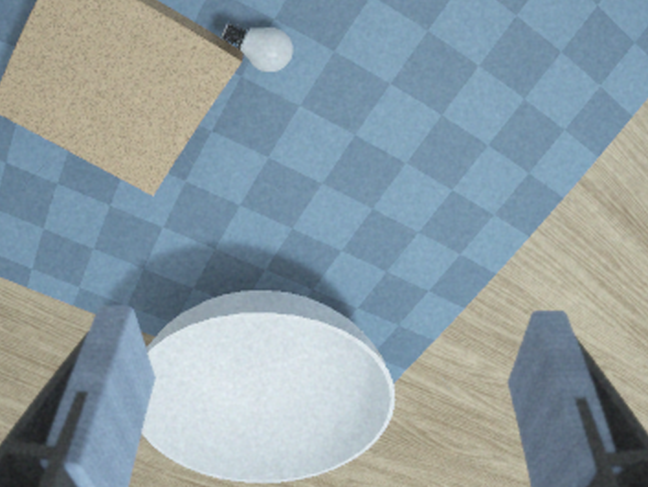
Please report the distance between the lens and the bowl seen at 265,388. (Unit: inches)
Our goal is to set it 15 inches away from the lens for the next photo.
18 inches from the camera.
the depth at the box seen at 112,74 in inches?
I'd say 11 inches.
